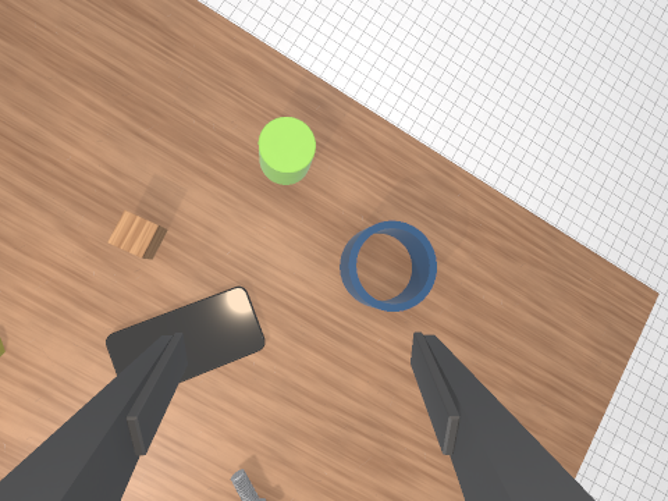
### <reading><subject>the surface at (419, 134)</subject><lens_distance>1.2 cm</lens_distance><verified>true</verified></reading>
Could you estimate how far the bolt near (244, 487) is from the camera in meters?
approximately 0.376m

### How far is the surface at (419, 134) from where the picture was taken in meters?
I think there's been a mix-up: it looks like 1.16m, not 1.2 cm.

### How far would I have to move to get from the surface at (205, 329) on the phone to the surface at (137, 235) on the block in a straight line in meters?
approximately 0.115m

